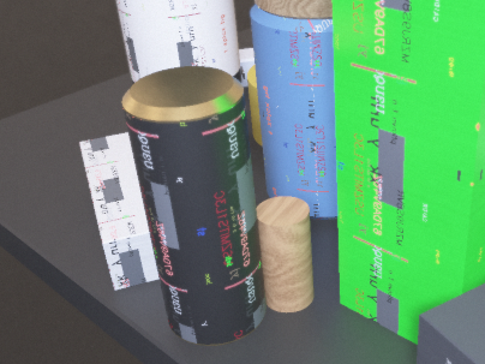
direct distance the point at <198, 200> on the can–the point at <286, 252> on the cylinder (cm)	7
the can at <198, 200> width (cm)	5
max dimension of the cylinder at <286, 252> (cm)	6
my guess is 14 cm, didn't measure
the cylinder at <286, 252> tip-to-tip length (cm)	6
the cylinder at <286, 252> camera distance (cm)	36
